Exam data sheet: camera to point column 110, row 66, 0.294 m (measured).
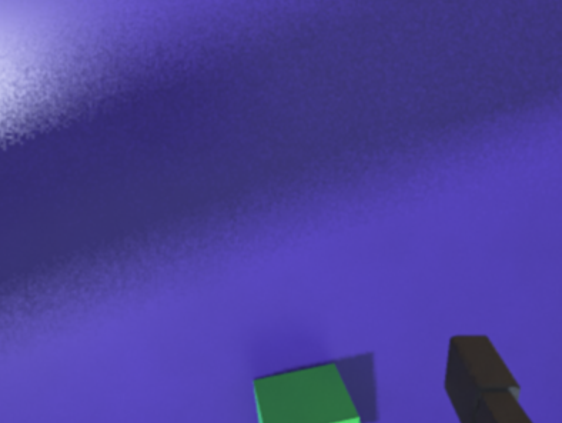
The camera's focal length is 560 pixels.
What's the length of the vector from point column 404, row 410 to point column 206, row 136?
In the real scene, point column 404, row 410 and point column 206, row 136 are separated by 0.245 m, point to point.
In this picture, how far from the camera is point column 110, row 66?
The range from the camera to point column 110, row 66 is 0.294 m.
